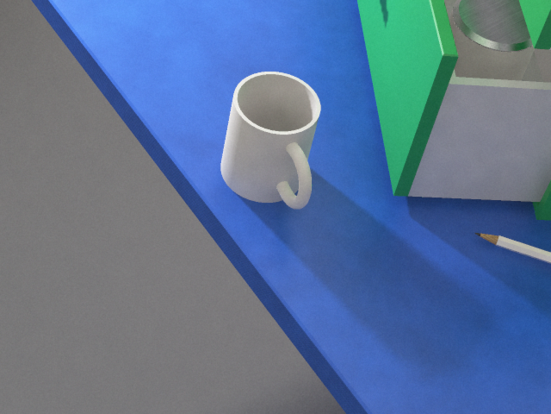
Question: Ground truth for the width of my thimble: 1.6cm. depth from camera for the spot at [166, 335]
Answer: 174.5cm.

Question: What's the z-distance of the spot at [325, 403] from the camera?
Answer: 171.4cm.

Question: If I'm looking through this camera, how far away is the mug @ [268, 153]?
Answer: 94.8cm.

